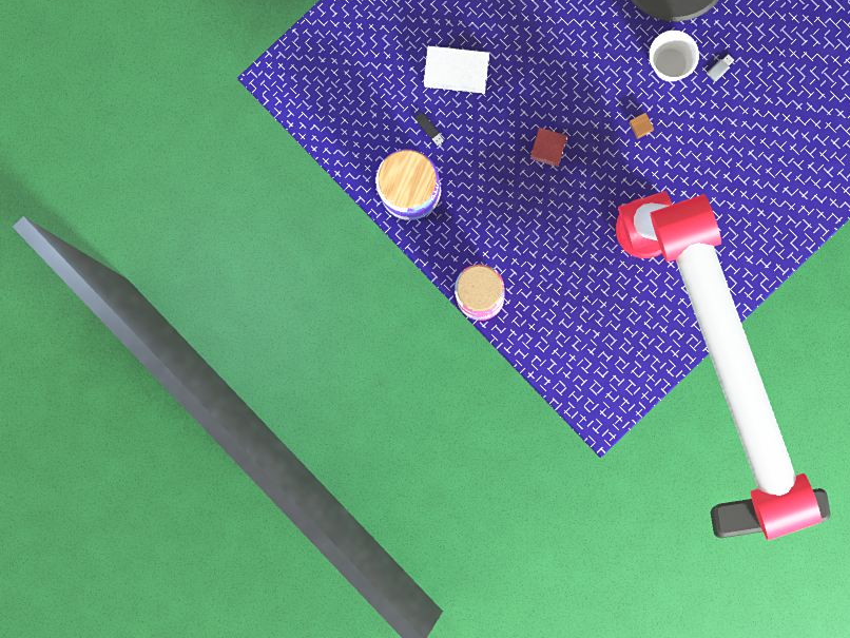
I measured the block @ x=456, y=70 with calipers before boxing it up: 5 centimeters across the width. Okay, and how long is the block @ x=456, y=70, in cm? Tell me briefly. 8 centimeters.
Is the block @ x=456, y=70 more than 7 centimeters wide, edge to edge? Nope.
